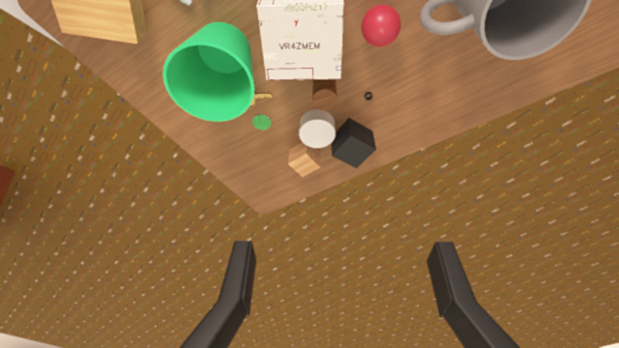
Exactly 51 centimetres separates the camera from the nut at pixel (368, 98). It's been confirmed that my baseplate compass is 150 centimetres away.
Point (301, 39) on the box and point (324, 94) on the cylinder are 10 centimetres apart.
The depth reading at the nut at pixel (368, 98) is 51 centimetres.
